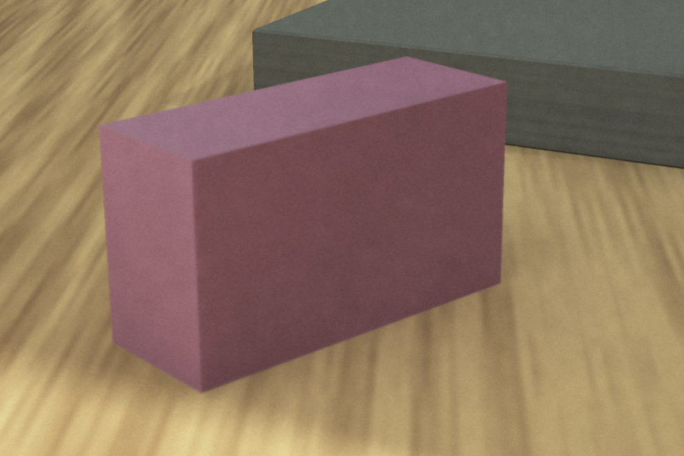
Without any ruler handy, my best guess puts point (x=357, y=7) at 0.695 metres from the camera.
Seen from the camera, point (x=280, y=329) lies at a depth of 0.303 metres.
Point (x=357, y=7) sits 0.504 metres from the camera.
